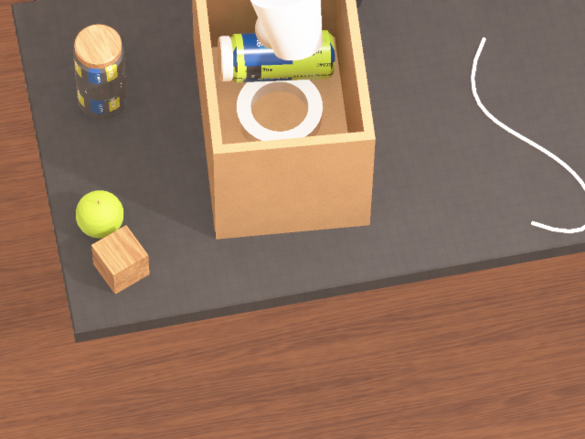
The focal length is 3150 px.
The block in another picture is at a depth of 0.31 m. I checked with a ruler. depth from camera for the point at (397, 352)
Around 4.98 m.

